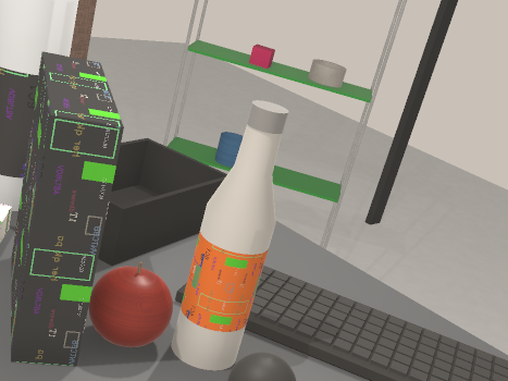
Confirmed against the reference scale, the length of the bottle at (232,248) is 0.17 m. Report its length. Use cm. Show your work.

Actual span ≈ 17.0 cm (from the question)
So the length is 17.0 cm.
